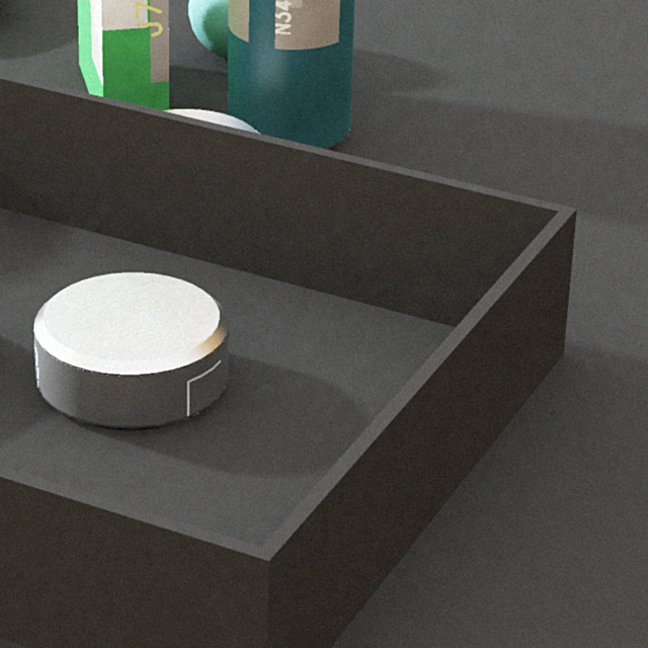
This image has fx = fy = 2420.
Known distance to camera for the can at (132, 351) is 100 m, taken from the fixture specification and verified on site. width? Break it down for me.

100 m can't be right, so I'll go by the picture.
Distance from the camera ≈ 104.7 cm
Opposite edges: (34, 351), (228, 351)
Span in the image = 228 - 34 = 194 px
Real span = distance from the camera * span in the image / focal length = 104.7 * 194 / 2420 = 8.4 cm
